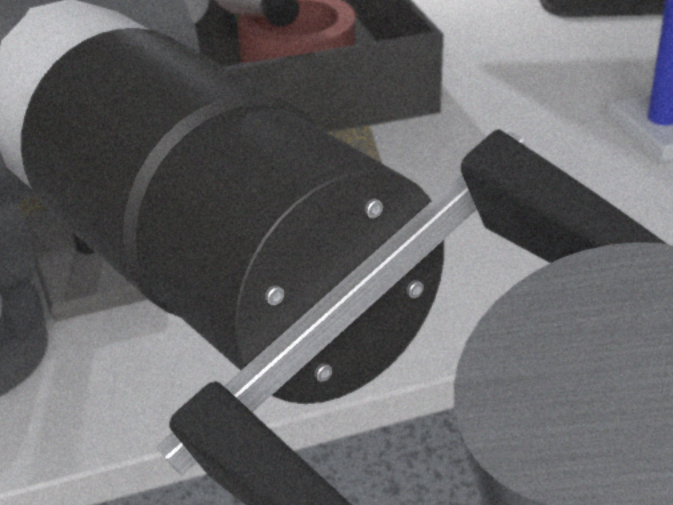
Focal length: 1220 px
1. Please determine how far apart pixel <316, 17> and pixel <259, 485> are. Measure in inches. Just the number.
35.8
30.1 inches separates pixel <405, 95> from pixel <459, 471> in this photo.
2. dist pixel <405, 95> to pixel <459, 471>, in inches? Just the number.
30.1
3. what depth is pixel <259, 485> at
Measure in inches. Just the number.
10.6
